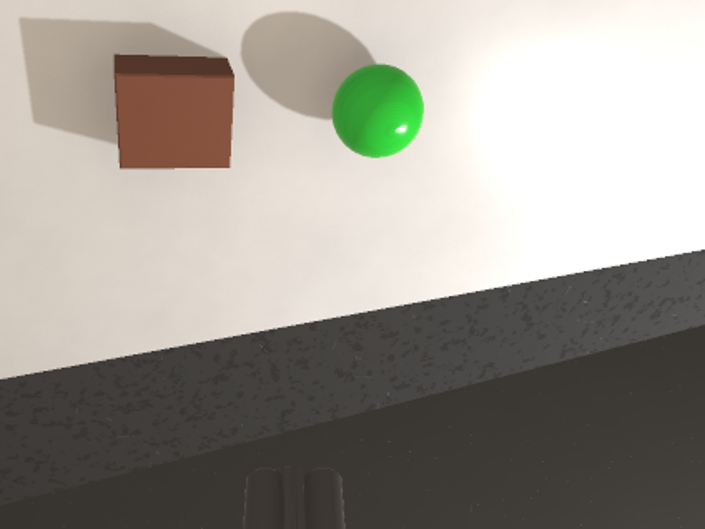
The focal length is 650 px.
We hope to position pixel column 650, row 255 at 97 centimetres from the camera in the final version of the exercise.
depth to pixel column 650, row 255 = 45.8 centimetres.
